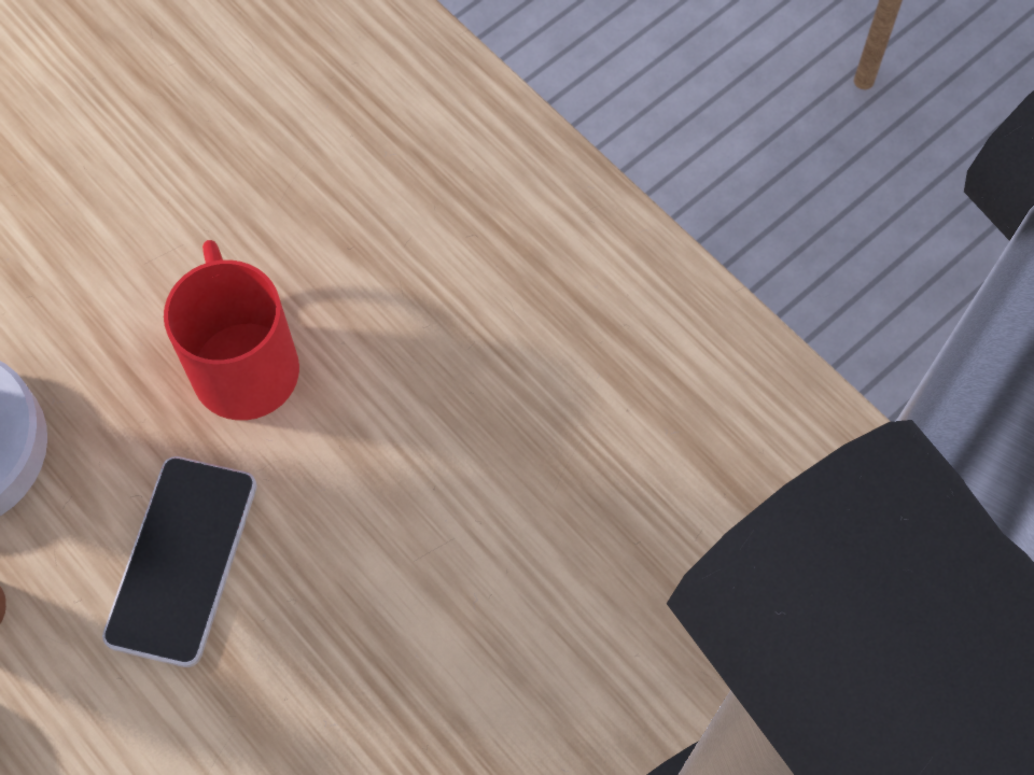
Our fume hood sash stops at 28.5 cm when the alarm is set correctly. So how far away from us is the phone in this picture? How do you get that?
Actual size: about 6.9 cm
Endpoints: (134, 545), (227, 576)
Apparent size = sqrt((227 - 134)^2 + (576 - 545)^2) = 98 px
Focal length: about 1590 px
Depth = focal length * actual size / apparent size = 1590 * 6.9 / 98 = 111.9 cm
